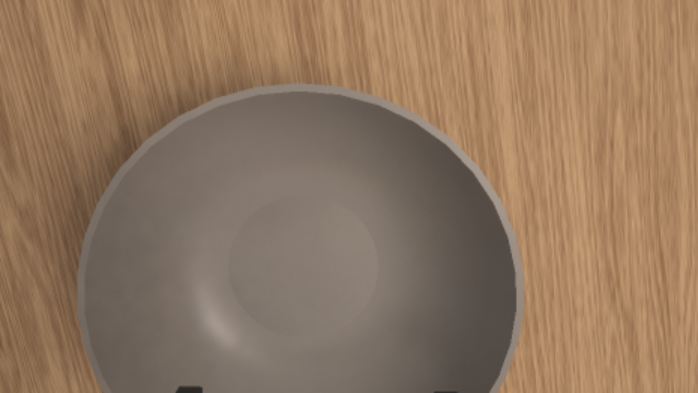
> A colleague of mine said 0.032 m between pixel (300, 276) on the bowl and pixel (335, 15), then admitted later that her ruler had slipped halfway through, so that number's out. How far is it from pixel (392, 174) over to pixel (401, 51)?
0.058 m.
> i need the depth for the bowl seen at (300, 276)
0.268 m.
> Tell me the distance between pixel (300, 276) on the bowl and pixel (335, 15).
0.127 m.
